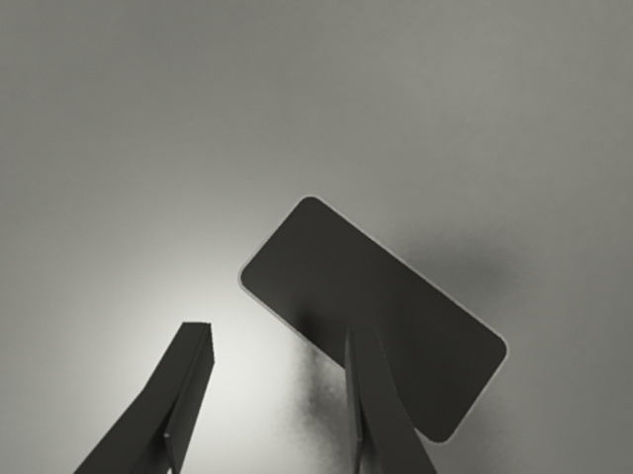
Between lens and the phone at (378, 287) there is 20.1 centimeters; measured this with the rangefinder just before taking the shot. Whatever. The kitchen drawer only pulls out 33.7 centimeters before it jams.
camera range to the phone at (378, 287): 20.1 centimeters.
